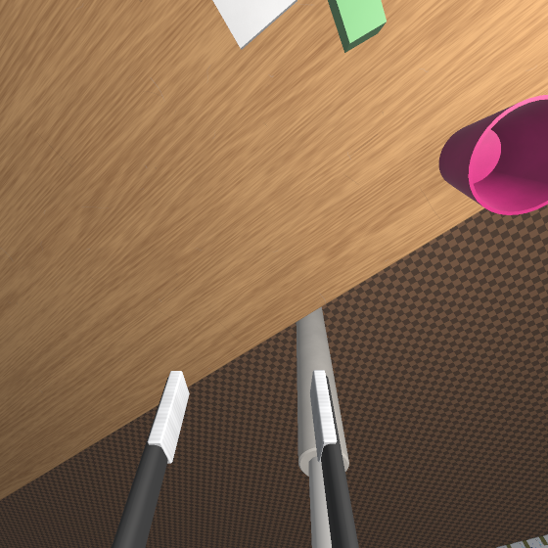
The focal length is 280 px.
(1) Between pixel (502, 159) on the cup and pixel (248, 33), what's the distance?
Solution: 29.1 centimetres.
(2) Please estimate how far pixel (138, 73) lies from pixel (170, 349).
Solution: 36.1 centimetres.
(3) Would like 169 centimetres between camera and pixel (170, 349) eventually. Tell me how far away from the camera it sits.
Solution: 44.5 centimetres.
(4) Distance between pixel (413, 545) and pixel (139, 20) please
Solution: 261.8 centimetres.
